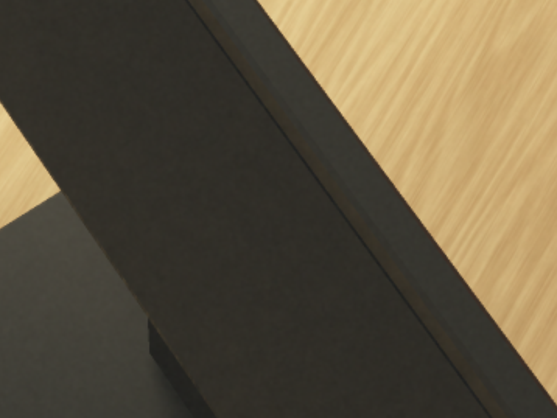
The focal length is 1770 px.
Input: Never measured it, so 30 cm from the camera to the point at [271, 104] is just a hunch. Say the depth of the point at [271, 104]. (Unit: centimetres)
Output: 30.9
